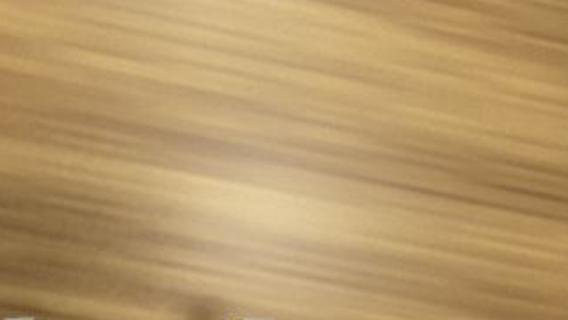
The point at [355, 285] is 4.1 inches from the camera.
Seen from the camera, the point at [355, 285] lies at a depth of 4.1 inches.
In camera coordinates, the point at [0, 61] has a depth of 3.9 inches.
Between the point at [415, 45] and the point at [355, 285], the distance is 1.5 inches.
